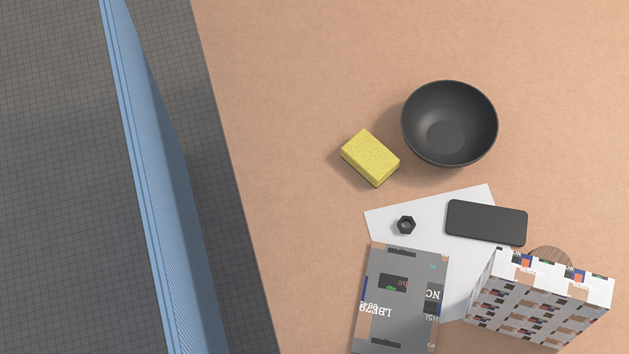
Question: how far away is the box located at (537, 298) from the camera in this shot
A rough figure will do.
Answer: 1.3m

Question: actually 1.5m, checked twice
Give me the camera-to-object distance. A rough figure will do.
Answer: 1.5m

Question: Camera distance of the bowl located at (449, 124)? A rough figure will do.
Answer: 2m

